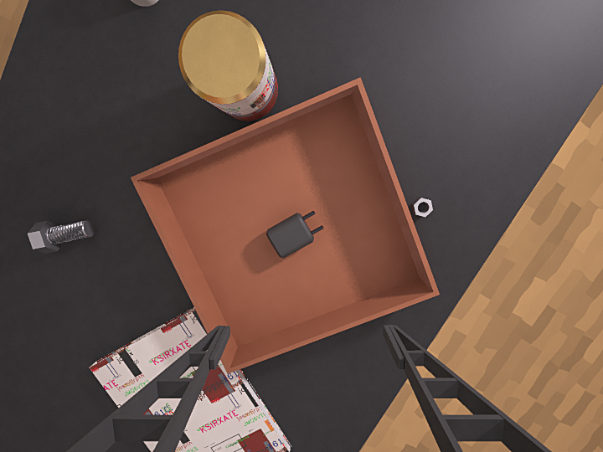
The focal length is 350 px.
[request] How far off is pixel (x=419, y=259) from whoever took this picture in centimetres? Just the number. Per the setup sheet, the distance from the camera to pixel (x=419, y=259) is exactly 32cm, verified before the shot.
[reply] 32
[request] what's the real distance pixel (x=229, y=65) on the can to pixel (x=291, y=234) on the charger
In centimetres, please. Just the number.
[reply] 16
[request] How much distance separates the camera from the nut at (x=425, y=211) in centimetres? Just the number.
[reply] 34
